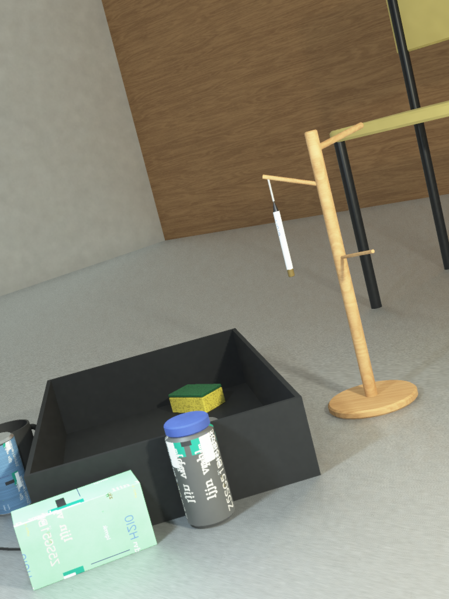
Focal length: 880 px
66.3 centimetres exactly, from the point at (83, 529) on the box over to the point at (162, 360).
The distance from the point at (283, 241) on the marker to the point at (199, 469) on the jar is 45.5 centimetres.
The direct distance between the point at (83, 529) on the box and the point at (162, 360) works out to 66.3 centimetres.
